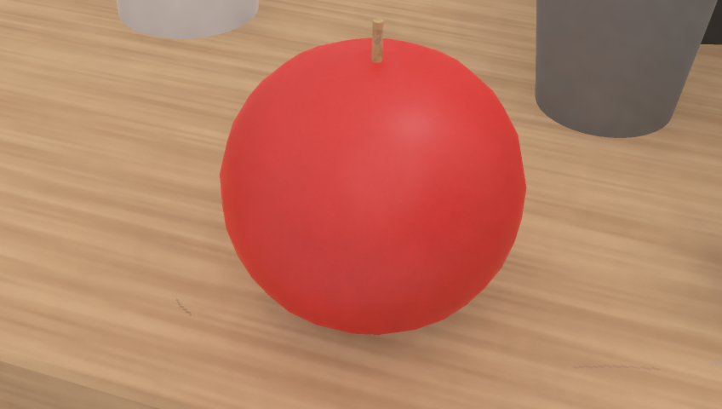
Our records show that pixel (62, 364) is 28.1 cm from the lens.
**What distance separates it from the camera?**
The camera sees pixel (62, 364) at a depth of 28.1 cm.

